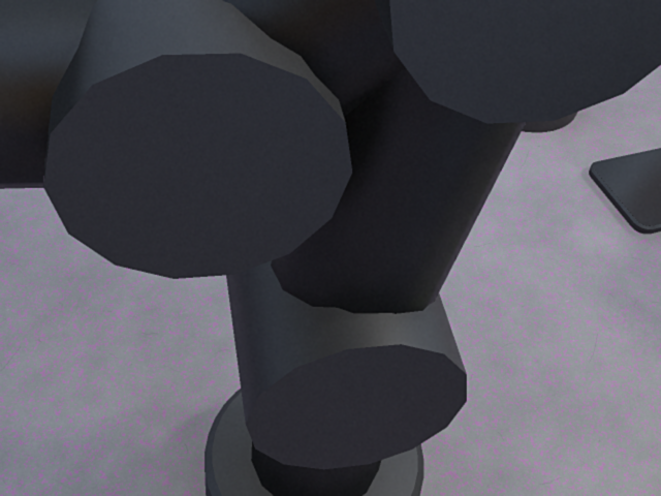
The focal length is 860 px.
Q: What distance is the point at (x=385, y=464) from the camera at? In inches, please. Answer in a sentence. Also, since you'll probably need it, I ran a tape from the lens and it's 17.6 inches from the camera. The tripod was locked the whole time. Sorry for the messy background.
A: That's 17.6 inches.
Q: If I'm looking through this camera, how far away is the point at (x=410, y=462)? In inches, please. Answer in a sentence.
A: The depth is 17.7 inches.
